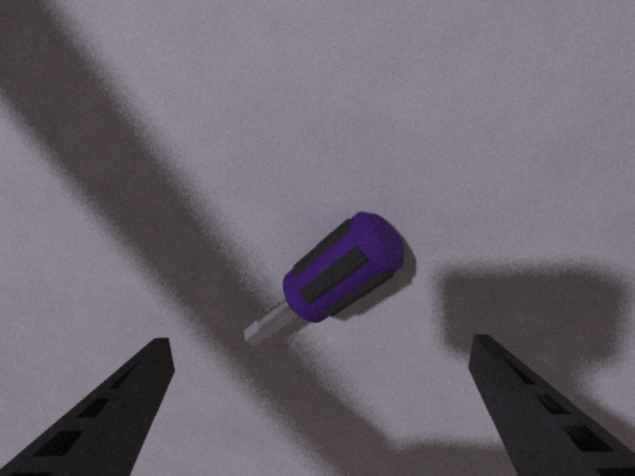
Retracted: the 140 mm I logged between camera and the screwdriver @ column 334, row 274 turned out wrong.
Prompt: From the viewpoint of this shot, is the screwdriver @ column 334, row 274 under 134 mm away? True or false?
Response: true

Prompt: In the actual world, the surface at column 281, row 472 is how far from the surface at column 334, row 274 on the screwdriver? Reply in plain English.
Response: In the real scene, the surface at column 334, row 274 on the screwdriver and the surface at column 281, row 472 are separated by 187 mm, point to point.

